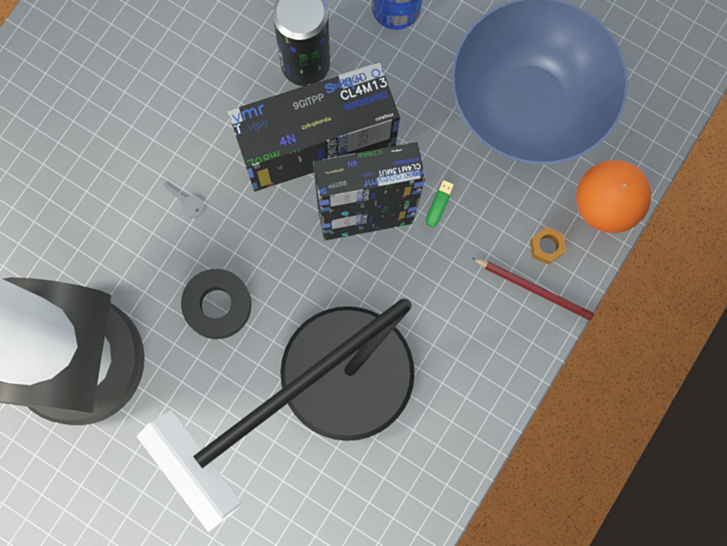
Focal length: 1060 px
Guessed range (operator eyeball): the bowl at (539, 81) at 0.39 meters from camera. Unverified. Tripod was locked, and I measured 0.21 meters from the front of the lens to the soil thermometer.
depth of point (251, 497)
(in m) 1.049 meters
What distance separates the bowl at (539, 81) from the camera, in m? 1.128 meters
